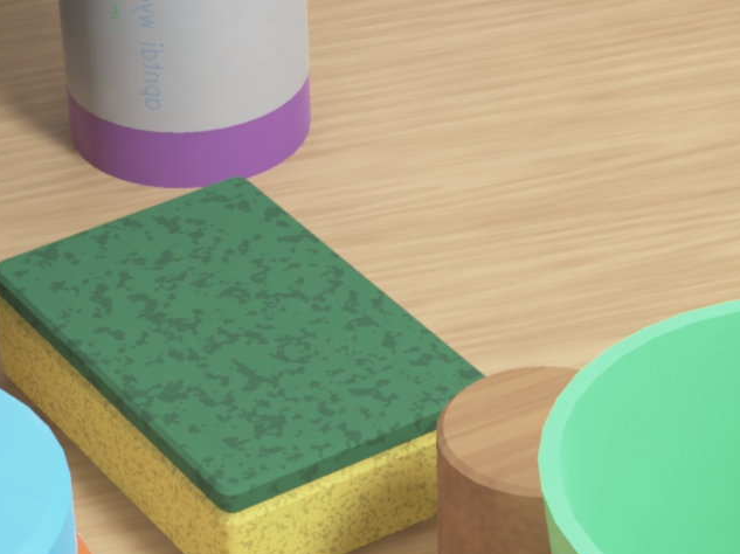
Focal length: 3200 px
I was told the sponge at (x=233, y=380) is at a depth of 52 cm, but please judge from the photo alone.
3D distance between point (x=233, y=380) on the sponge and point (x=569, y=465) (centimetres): 15
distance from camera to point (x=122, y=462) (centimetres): 63.1
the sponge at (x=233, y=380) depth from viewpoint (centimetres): 62.3
